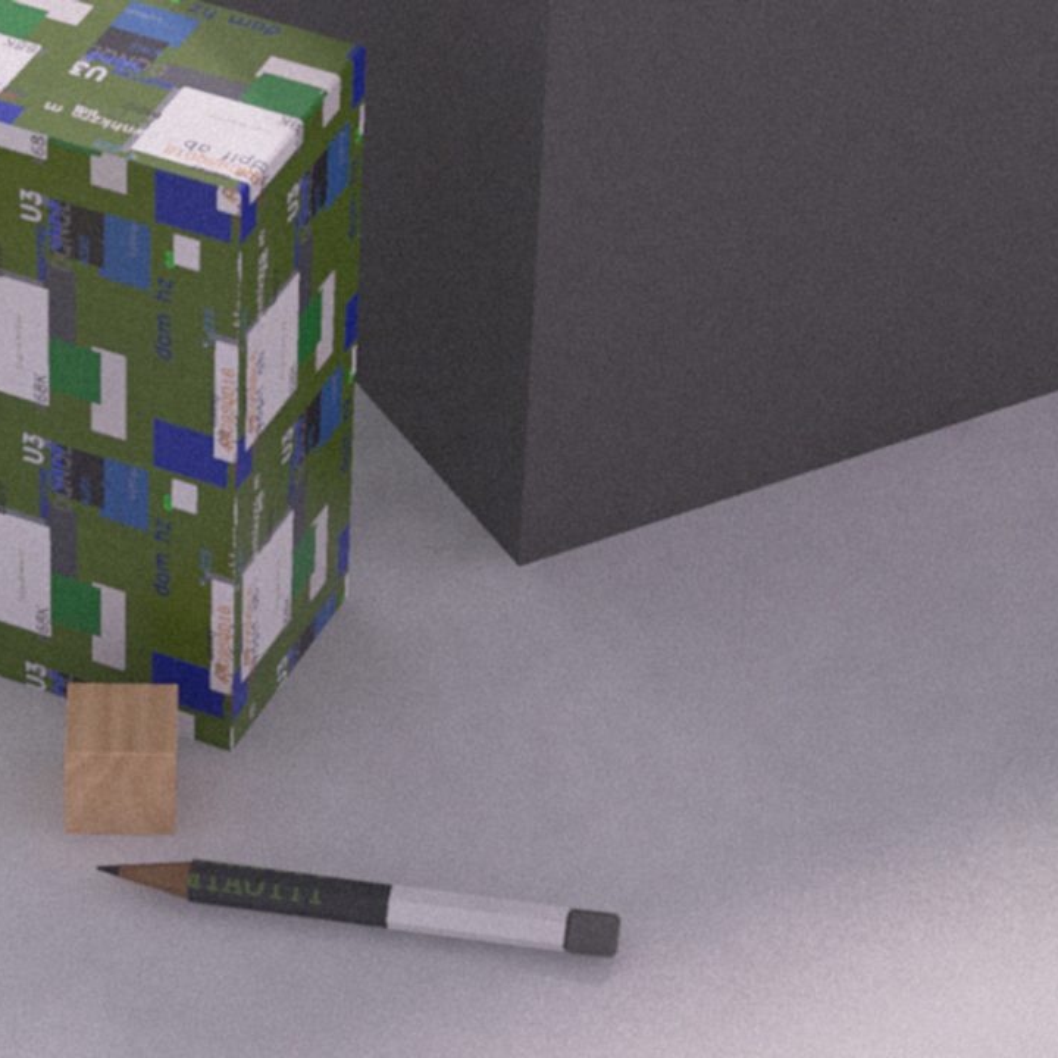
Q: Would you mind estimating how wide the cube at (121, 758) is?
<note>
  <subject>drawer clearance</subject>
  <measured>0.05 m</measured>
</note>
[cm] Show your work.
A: Distance ≈ 132.5 cm
Edge pixels: (65, 758), (175, 760)
Size in pixels = √((175 − 65)² + (760 − 758)²) = 110 px
Focal length ≈ 5880 px
True size = distance × size in pixels / focal length = 132.5 × 110 / 5880 = 2.5 cm
